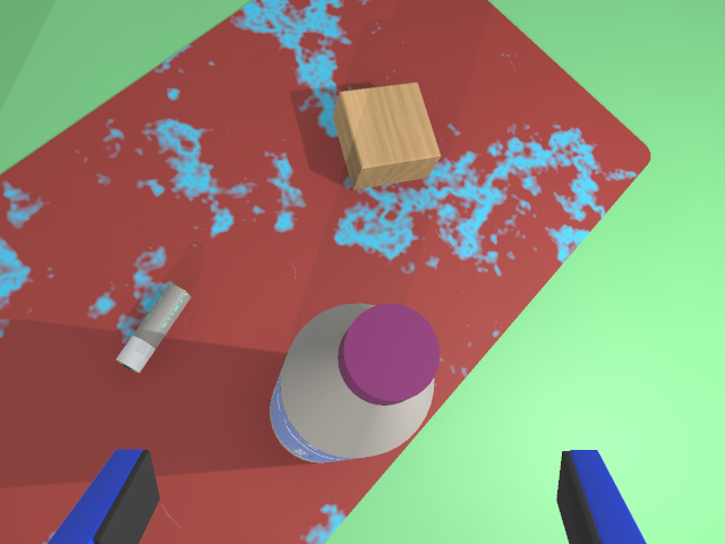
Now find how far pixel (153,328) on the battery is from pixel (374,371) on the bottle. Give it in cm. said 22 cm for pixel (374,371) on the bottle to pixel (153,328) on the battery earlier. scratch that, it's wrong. 20 cm
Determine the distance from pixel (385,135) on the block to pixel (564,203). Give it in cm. 14 cm
